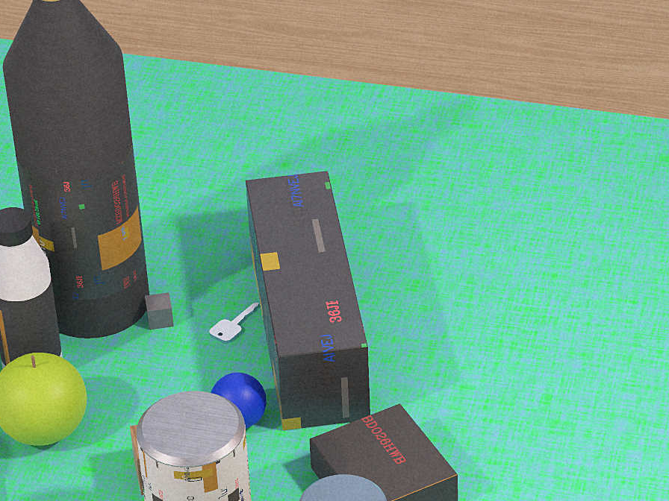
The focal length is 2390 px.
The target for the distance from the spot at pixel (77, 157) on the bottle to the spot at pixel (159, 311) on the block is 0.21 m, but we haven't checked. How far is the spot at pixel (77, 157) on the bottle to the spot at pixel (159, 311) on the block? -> ~0.17 m.
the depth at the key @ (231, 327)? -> ~1.86 m.
